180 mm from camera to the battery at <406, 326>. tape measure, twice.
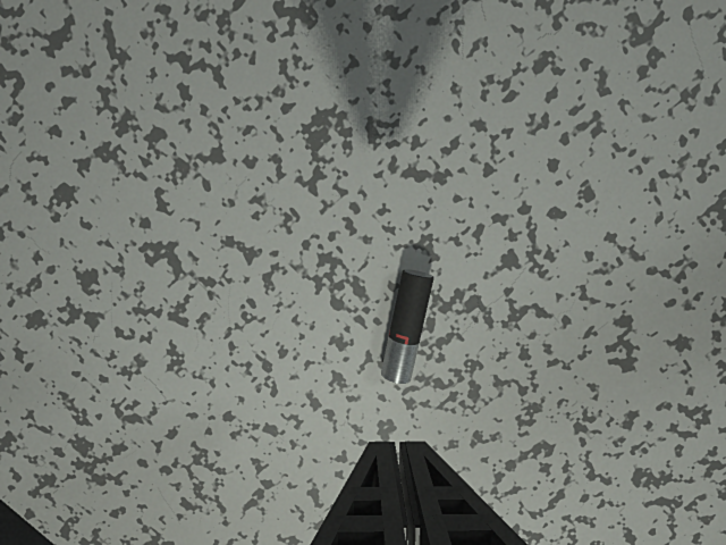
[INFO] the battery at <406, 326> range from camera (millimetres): 180
